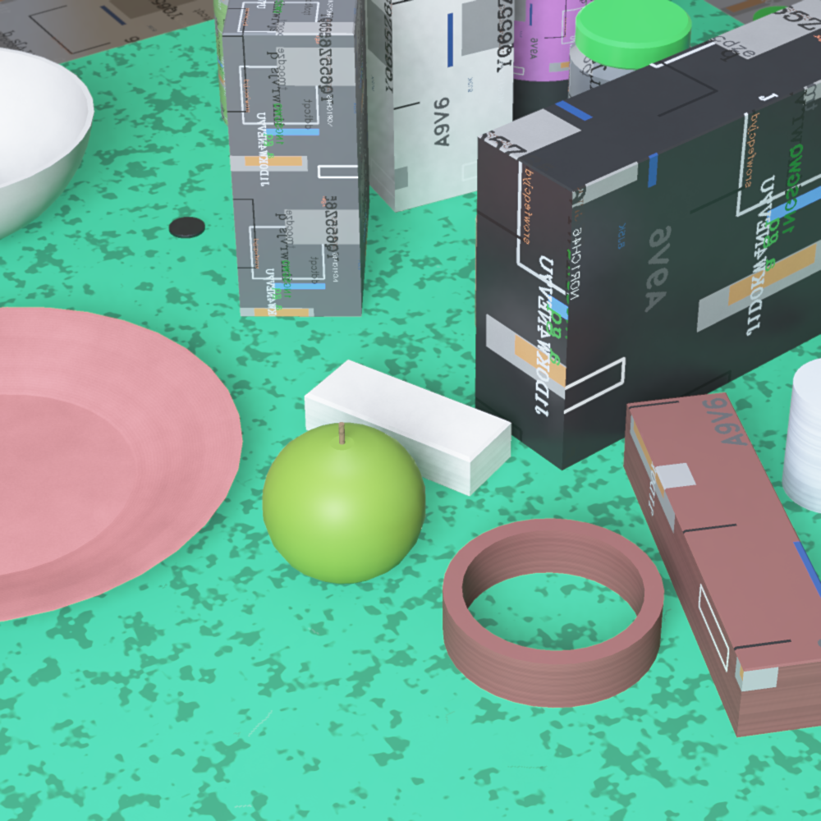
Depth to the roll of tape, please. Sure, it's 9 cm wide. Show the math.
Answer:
Real size = 9.0 cm (given)
Edges: (442, 612), (662, 612)
Size in pixels = 662 − 442 = 220 px
Focal length ≈ 2230 px
Depth = focal length × real size ÷ size in pixels = 2230 × 9.0 ÷ 220 = 91.2 cm
